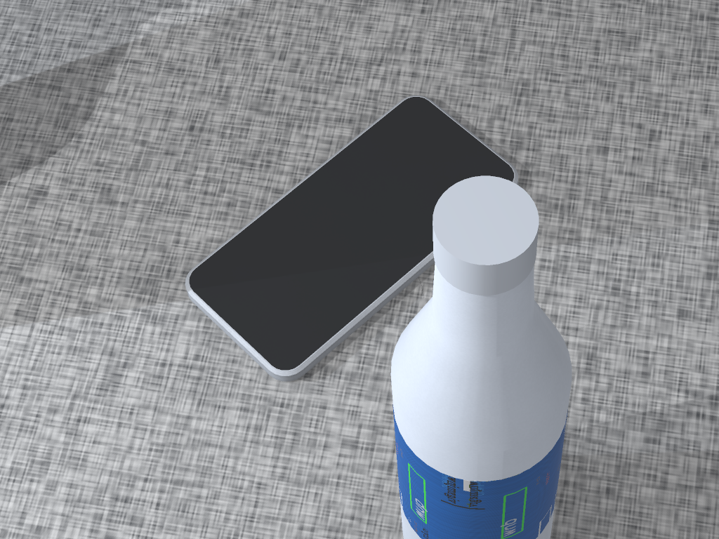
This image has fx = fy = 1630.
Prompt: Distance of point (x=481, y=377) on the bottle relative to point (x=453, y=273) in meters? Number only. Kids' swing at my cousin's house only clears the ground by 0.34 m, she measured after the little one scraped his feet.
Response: 0.053

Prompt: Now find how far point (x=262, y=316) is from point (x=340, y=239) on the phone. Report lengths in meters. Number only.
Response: 0.051

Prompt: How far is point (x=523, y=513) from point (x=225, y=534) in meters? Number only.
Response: 0.142

